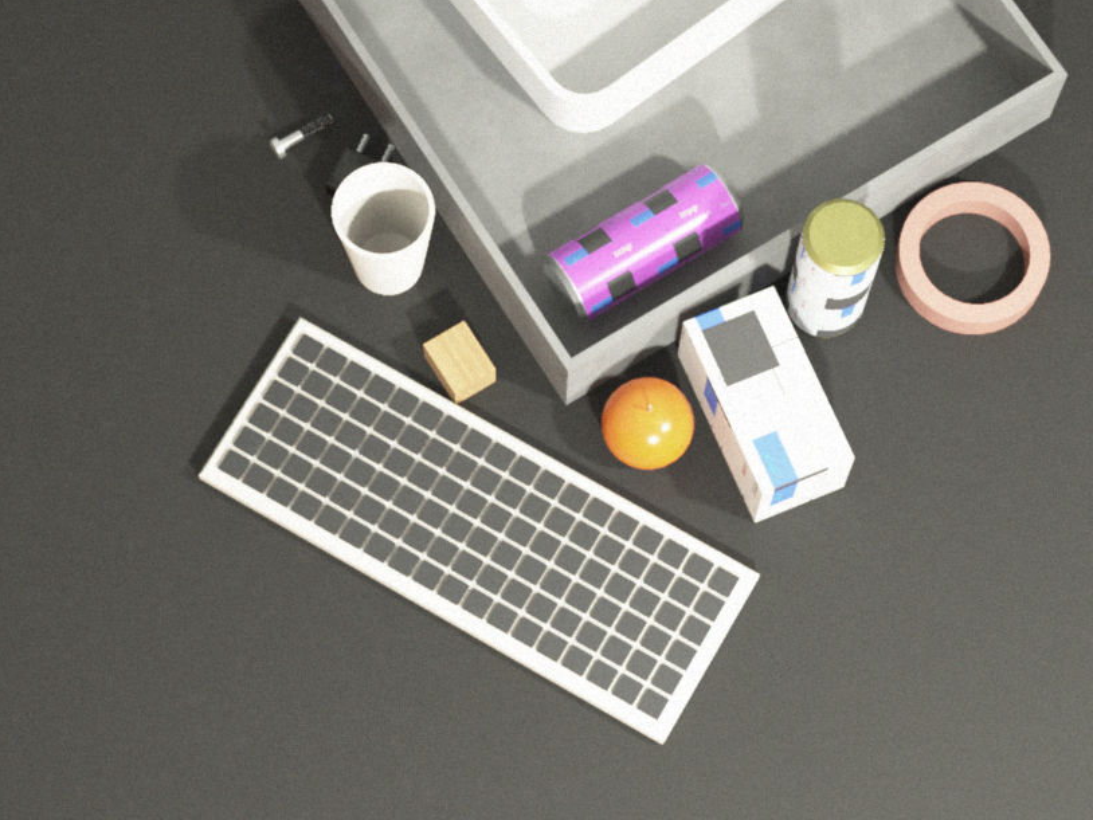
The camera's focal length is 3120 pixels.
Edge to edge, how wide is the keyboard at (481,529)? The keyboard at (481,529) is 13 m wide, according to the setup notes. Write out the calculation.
13 m can't be right, so I'll go by the picture.
Depth ≈ 208.5 cm
Edges: (430, 609), (525, 444)
Apparent span = √((525 - 430)² + (609 - 444)²) = 190 px
Physical span = depth × apparent span / focal length = 208.5 × 190 / 3120 = 12.7 cm
